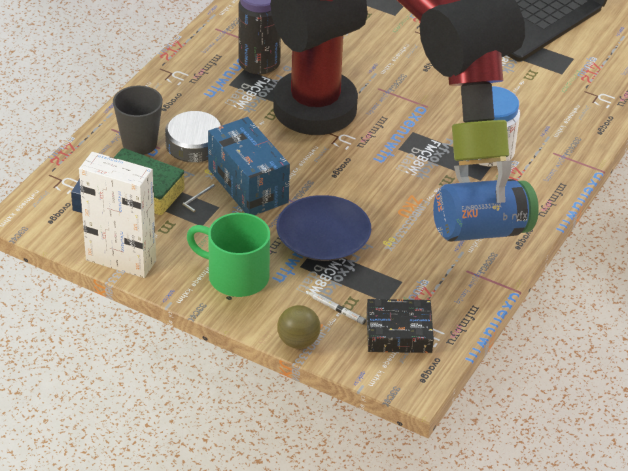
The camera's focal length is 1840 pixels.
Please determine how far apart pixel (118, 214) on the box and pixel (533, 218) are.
0.55 m.
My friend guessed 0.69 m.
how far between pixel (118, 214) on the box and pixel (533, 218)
0.55 m.
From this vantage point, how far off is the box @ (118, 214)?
2.44 m.
